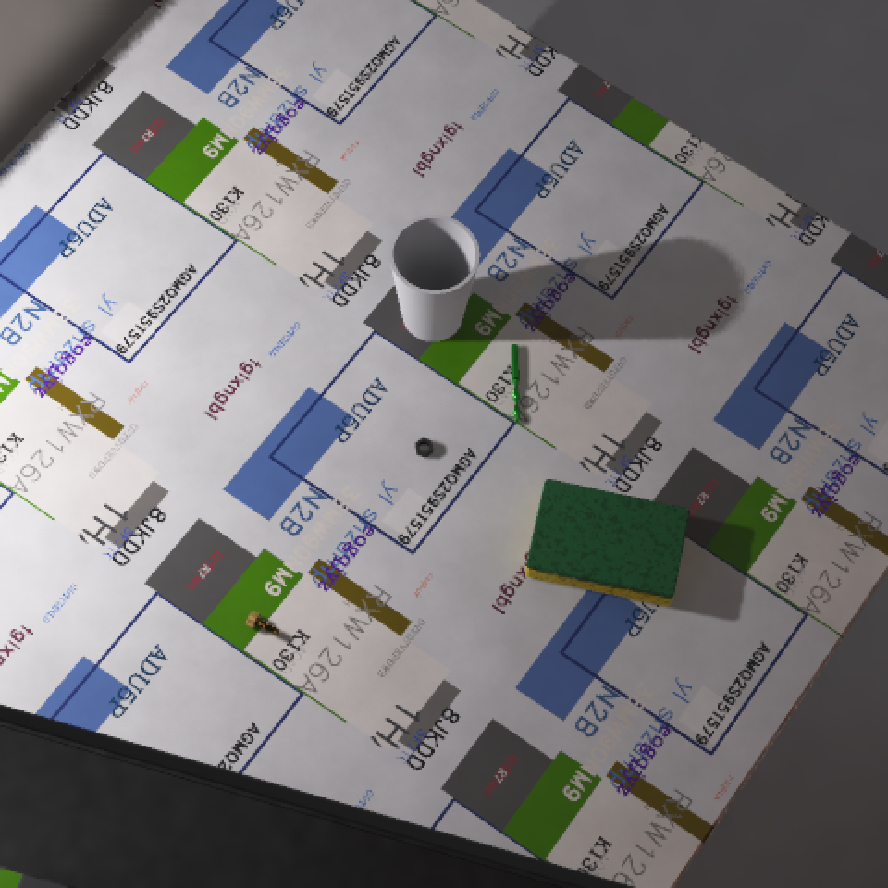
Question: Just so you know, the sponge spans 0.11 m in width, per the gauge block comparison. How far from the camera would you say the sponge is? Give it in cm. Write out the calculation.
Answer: Real size ≈ 11.0 cm, as given
Edges: (597, 591), (618, 494)
Size in the image = √((618 − 597)² + (591 − 494)²) = 99 px
Focal length ≈ 2280 px
Depth = focal length × real size / size in the image = 2280 × 11.0 / 99 = 253.3 cm
